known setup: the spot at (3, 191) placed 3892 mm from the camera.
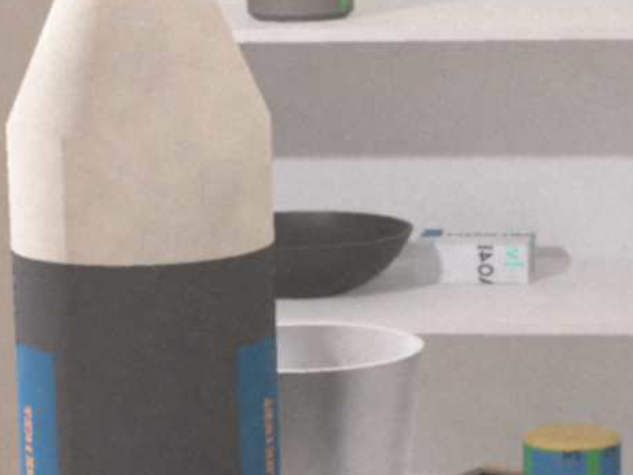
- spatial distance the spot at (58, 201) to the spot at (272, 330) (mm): 70
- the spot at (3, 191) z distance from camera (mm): 3892
